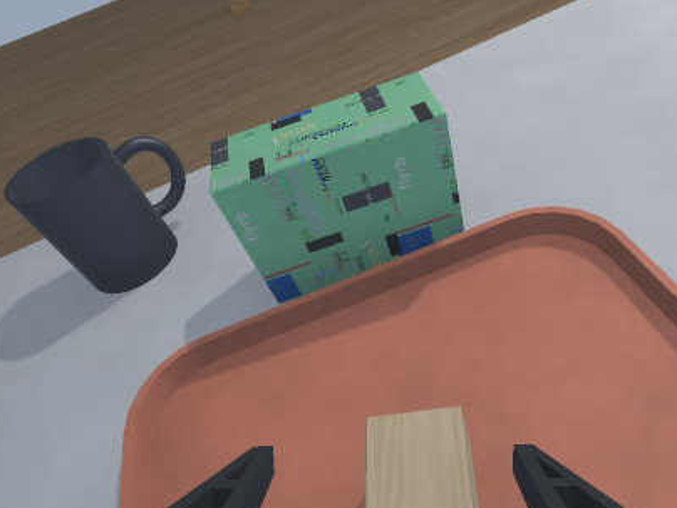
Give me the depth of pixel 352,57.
Approx. 223.4 cm.
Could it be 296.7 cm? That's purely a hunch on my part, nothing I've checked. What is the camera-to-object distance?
Approx. 223.4 cm.
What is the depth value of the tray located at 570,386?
Approx. 21.9 cm.
